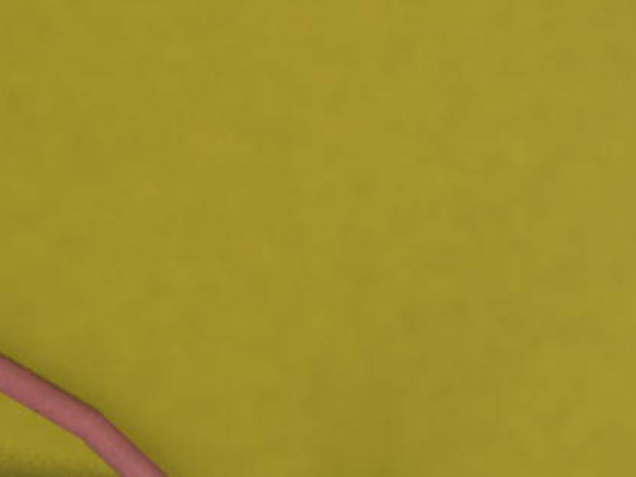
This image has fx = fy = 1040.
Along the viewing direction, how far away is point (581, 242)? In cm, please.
~11.3 cm
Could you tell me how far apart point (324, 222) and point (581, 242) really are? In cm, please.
~2.9 cm
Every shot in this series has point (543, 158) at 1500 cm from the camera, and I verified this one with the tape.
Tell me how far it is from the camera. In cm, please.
That 1500 cm doesn't fit this picture. I'd estimate 11.2 cm.
